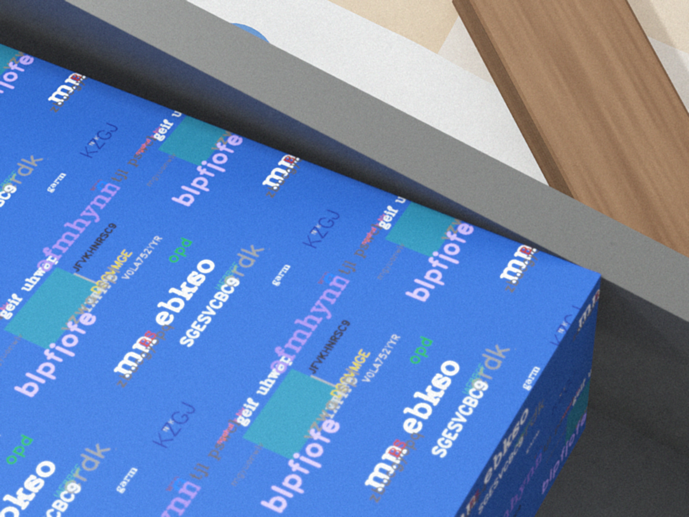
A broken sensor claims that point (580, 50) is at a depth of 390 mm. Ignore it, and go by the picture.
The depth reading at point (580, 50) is 510 mm.
